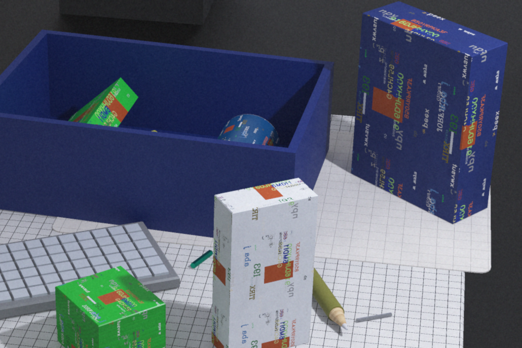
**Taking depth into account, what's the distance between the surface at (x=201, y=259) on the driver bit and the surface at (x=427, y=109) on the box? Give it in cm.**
roughly 32 cm

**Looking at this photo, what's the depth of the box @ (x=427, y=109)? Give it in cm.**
roughly 169 cm

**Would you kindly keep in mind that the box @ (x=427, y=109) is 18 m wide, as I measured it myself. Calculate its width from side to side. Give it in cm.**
That 18 m doesn't fit this picture. I'd estimate 18 cm.

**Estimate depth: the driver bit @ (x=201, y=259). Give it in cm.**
roughly 162 cm

